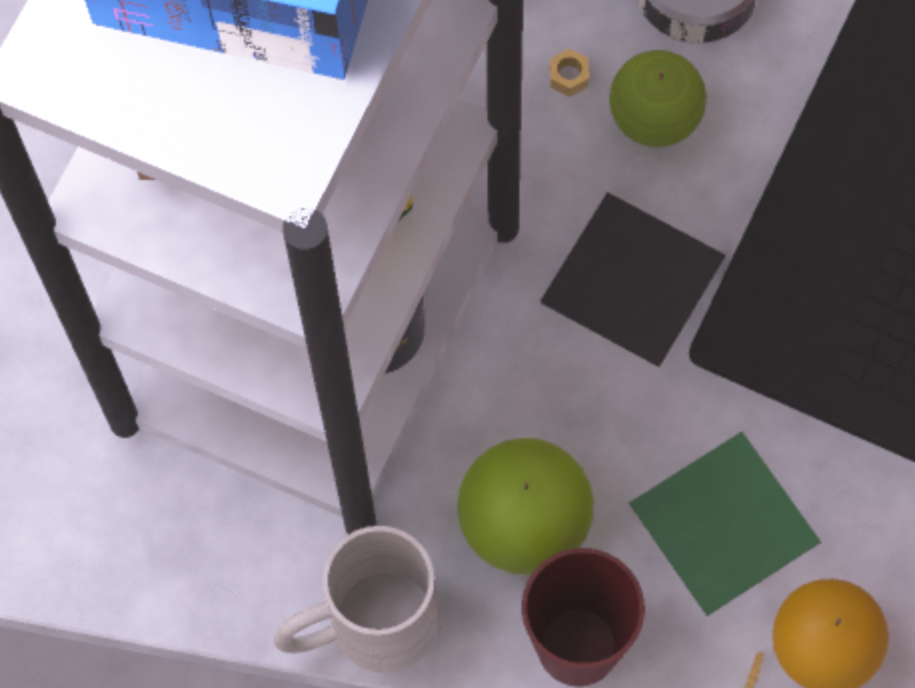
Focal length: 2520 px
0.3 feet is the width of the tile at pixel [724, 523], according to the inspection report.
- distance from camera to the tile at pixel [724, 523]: 5.5 feet
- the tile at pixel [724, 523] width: 0.3 feet
